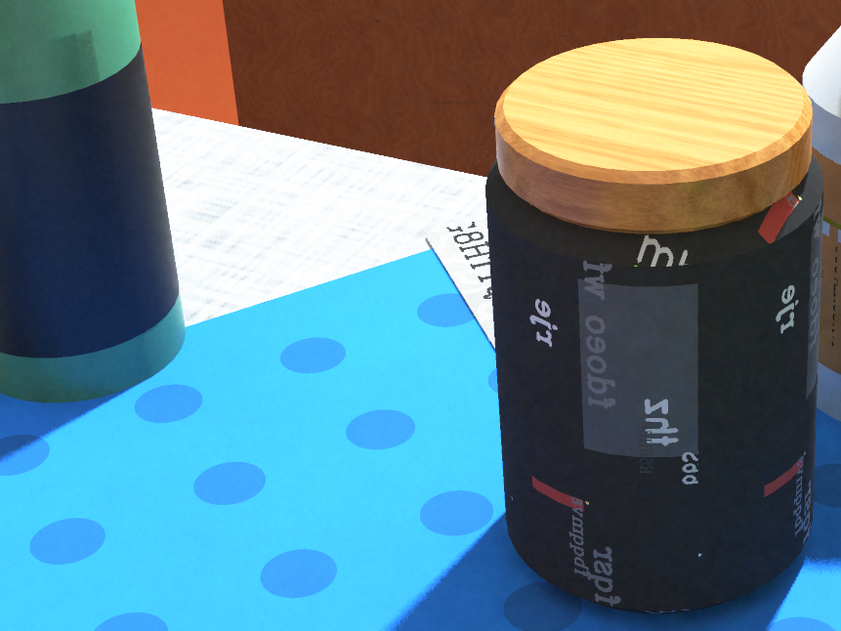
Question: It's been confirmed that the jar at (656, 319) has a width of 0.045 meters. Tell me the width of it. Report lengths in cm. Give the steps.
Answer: True span ~ 4.5 cm, as given
So the width is 4.5 cm.
